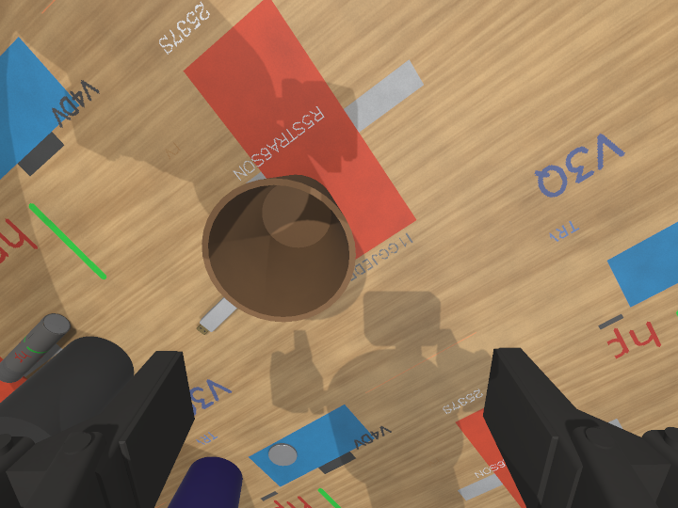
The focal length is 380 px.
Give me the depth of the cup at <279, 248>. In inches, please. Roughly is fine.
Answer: 10
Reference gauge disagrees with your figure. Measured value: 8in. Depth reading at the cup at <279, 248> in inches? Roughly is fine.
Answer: 8
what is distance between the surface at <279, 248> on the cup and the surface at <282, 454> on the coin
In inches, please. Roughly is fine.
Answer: 6
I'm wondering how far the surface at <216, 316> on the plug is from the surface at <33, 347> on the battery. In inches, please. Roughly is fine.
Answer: 4
